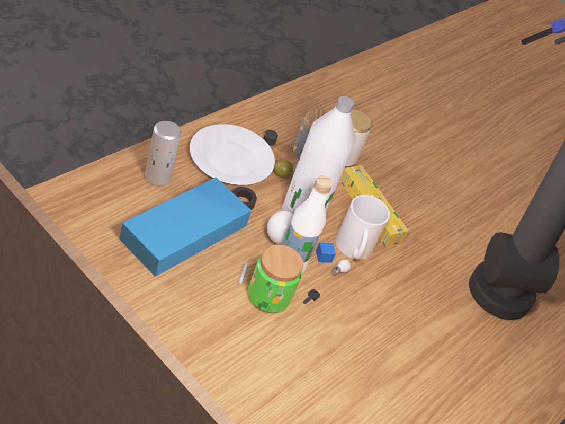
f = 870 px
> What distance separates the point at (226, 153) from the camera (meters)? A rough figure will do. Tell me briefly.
1.9 m, roughly.
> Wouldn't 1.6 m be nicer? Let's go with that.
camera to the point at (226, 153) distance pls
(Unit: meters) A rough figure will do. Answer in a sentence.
It's about 1.9 m away.
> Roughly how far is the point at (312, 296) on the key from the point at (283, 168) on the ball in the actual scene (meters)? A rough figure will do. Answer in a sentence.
They're about 0.3 m apart.
